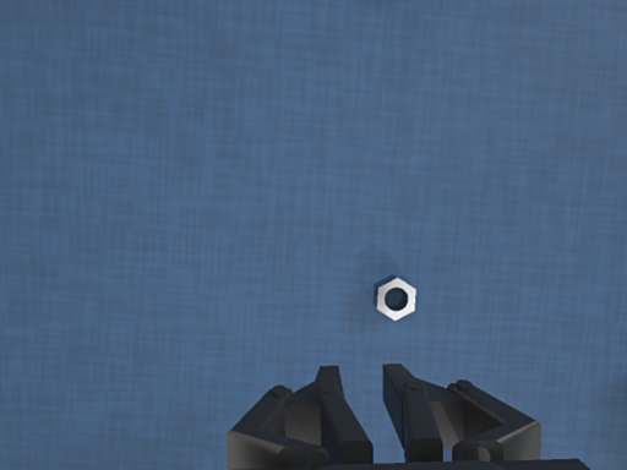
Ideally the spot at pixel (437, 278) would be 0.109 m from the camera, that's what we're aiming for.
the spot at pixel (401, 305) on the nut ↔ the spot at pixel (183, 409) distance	0.133 m
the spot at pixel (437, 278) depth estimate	0.166 m
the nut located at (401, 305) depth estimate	0.161 m
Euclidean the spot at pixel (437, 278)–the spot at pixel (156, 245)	0.153 m
